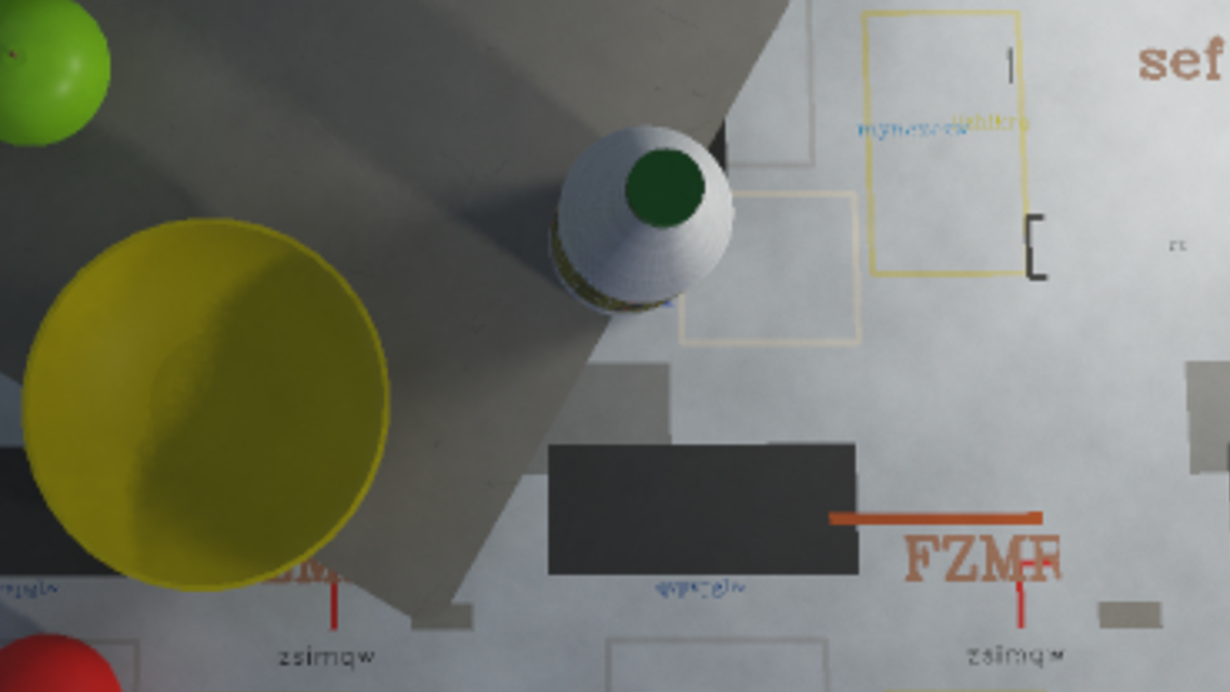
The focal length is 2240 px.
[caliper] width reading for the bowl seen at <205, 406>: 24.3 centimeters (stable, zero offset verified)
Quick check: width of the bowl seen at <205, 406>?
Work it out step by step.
Real size = 24.3 cm (your figure)
Answer: 24.3 cm
